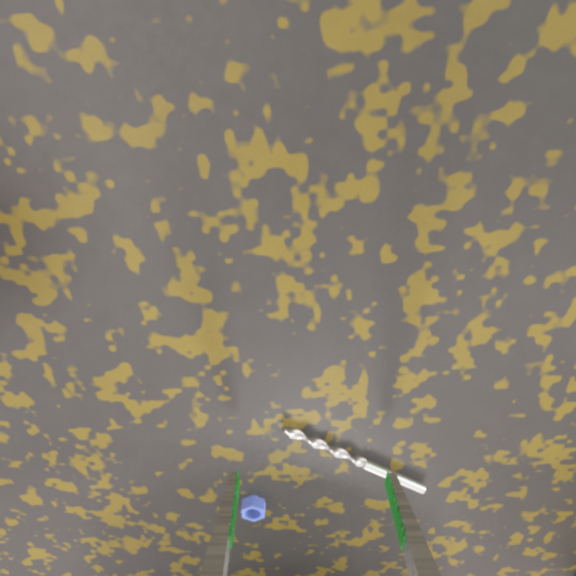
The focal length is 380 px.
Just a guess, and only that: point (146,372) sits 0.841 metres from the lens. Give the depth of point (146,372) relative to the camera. 0.13 metres
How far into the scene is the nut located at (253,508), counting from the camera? 0.157 metres
